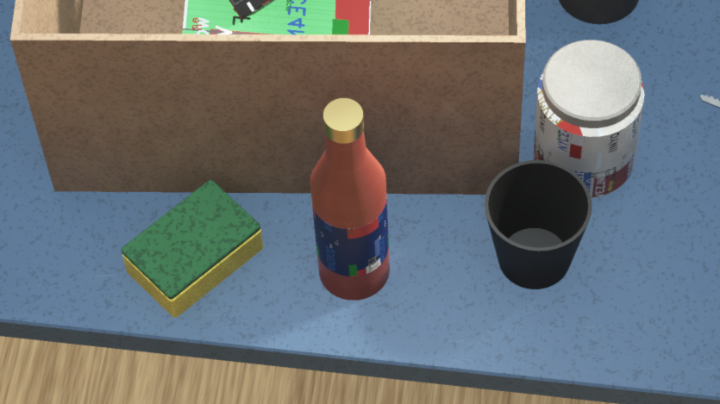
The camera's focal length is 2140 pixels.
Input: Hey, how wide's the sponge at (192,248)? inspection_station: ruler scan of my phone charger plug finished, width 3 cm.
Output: 7 cm
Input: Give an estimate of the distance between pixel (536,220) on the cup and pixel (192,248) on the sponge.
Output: 29 cm
